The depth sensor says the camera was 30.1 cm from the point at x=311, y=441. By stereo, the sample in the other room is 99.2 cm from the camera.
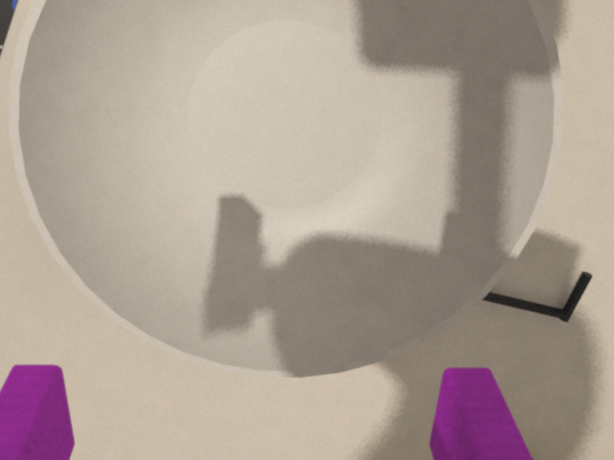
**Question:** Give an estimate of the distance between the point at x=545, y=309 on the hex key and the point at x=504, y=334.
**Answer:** Approx. 2.1 cm

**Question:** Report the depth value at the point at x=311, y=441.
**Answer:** 30.1 cm

